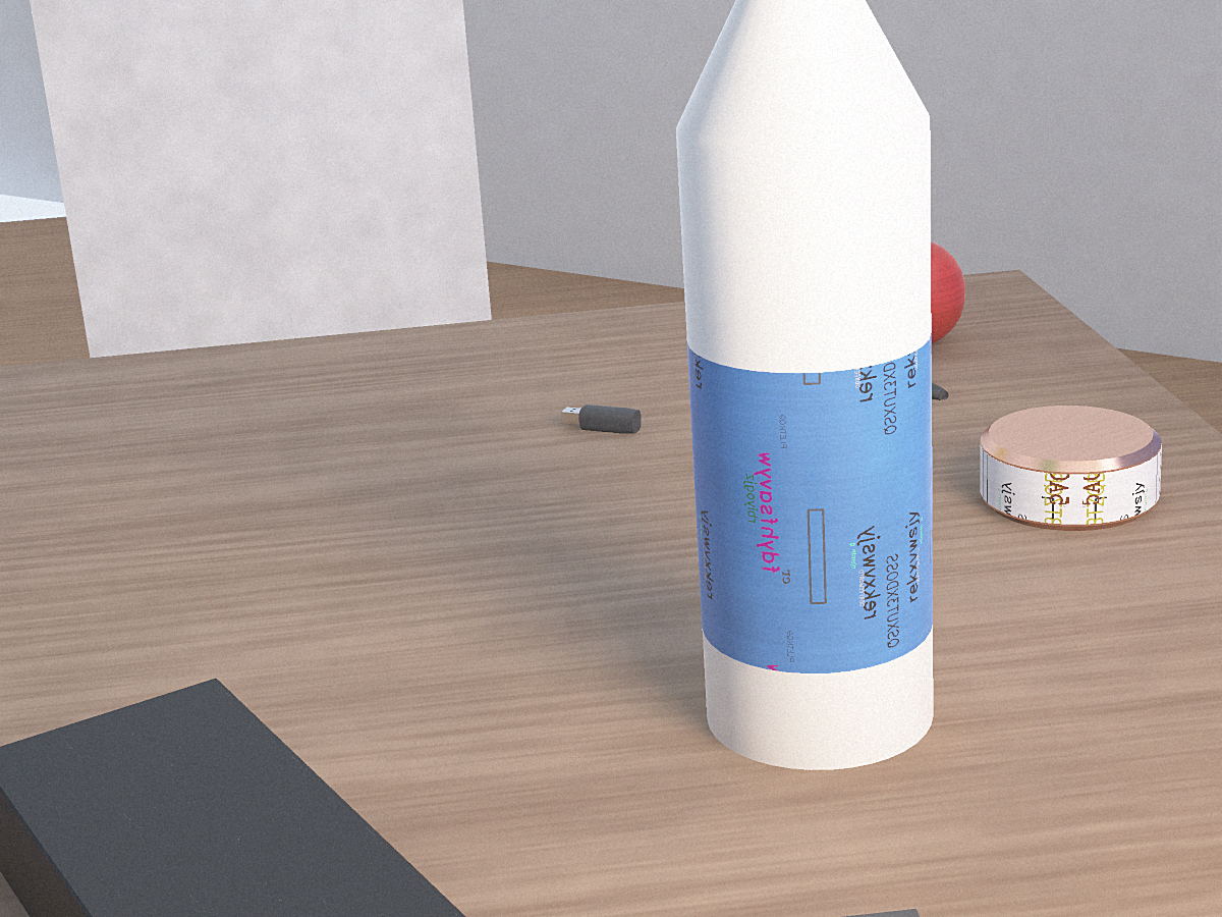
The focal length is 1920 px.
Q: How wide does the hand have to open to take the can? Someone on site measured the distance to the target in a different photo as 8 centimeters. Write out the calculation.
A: Distance: about 91.0 cm
Edge pixels: (980, 468), (1160, 468)
Span in the image = 1160 - 980 = 180 px
Physical span = distance * span in the image / focal length = 91.0 * 180 / 1920 = 8.5 cm
